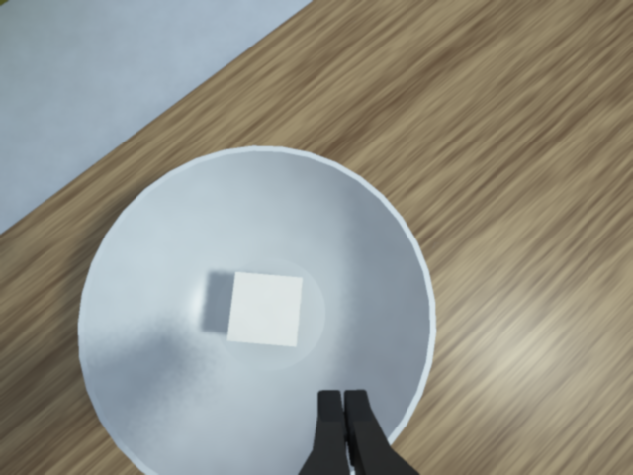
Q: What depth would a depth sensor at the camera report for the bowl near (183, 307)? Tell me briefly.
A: 26.2cm.
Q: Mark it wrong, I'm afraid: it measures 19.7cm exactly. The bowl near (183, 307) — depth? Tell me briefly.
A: 19.7cm.
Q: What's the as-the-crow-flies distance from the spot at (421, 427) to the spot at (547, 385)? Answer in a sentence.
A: I get 6.9cm.
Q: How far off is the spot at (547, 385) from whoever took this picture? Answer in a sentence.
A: The camera is 20.4cm from the spot at (547, 385).
